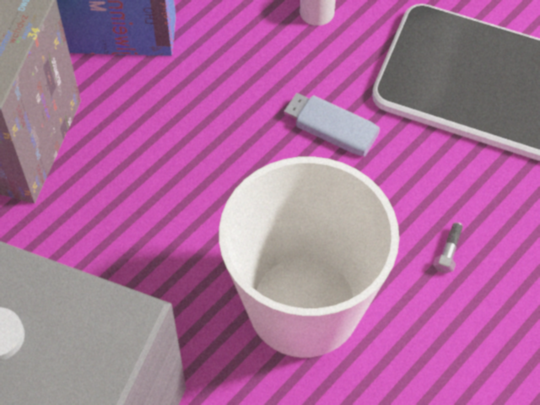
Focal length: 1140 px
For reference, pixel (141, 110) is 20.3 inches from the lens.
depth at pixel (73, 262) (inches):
18.8
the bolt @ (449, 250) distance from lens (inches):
18.7
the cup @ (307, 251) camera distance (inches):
18.6
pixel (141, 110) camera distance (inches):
20.3
